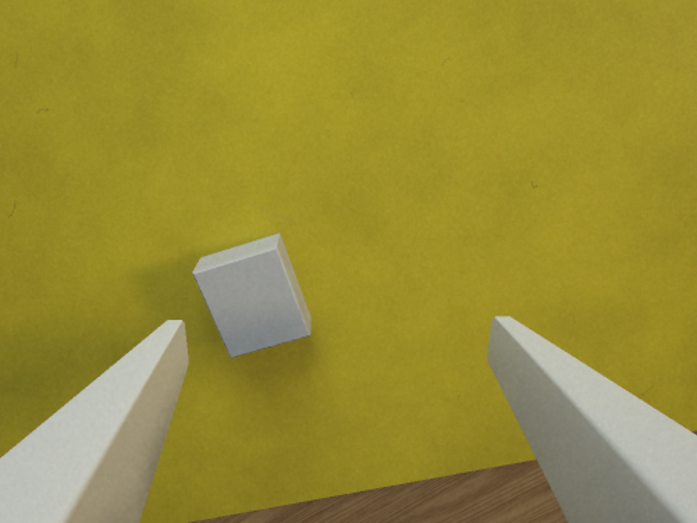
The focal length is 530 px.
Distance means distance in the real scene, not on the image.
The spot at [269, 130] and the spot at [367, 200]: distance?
47mm.
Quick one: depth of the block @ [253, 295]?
206mm.
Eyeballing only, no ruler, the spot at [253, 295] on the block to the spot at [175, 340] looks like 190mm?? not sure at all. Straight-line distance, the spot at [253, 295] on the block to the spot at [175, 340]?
56mm.
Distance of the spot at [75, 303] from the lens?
223mm.
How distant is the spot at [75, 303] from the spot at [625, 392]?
206mm.
